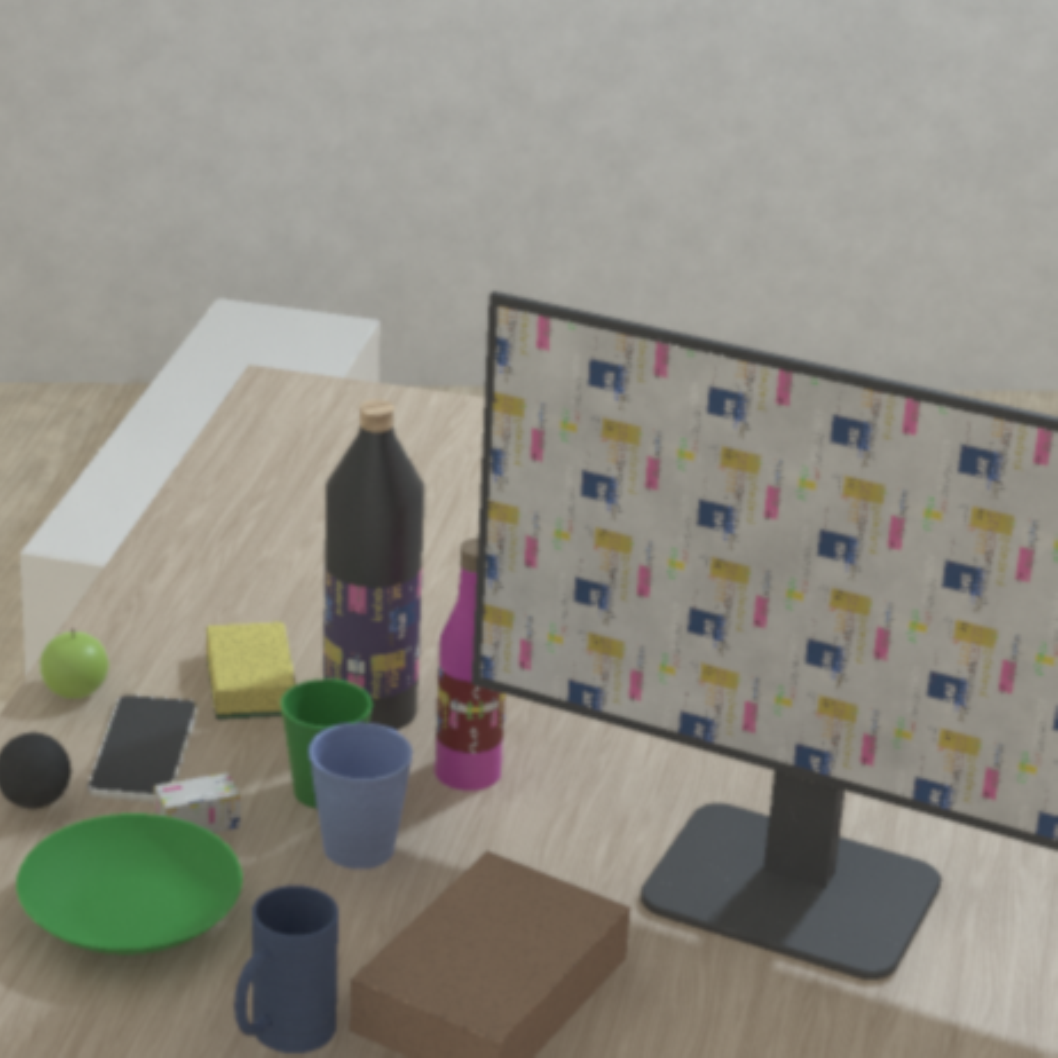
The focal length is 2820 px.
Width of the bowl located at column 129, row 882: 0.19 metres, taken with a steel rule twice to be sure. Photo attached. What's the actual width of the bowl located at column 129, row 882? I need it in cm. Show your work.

Physical size = 19.0 cm (from the question)
No estimate is needed, so the answer is 19.0 cm.
